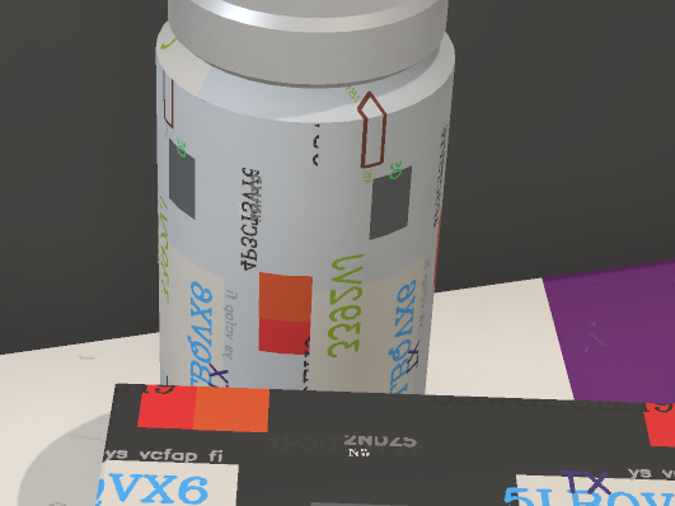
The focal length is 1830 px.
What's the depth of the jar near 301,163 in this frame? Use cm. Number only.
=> 35.4
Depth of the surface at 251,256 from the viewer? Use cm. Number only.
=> 36.8
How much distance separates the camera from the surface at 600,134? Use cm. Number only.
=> 48.8
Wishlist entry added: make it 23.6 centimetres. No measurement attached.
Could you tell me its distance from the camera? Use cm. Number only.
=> 48.8
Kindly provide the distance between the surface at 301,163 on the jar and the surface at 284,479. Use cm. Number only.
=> 6.6
